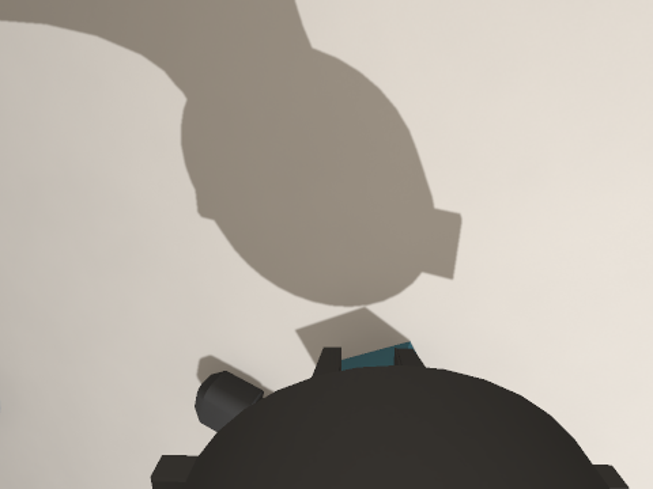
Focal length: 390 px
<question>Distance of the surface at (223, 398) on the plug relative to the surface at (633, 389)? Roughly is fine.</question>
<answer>About 17 cm</answer>
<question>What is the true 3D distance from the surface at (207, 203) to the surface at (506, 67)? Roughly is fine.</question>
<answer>About 13 cm</answer>
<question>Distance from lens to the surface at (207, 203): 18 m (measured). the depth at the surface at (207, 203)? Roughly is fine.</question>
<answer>18 m can't be right. It looks like about 18 cm.</answer>
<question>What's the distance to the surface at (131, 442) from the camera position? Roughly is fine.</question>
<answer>About 27 cm</answer>
